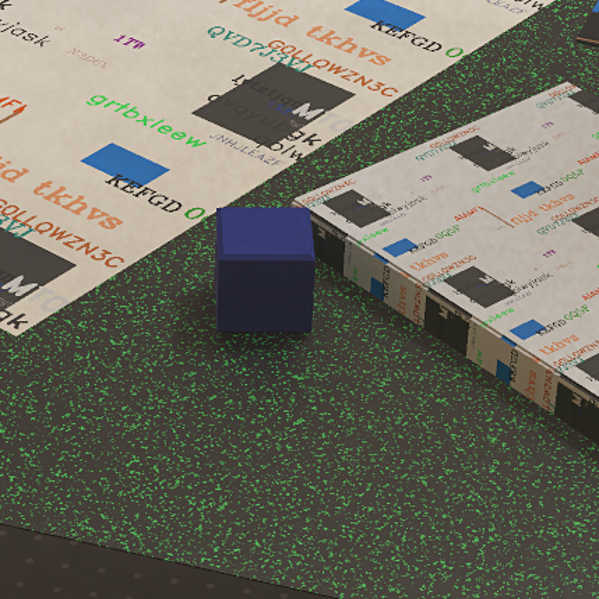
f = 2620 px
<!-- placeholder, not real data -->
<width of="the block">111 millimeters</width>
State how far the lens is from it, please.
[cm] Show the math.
Real span ≈ 2.9 cm
Edges: (215, 270), (313, 270)
Apparent span = 313 - 215 = 98 px
Distance = focal length × real span / apparent span = 2620 × 2.9 / 98 = 77.5 cm
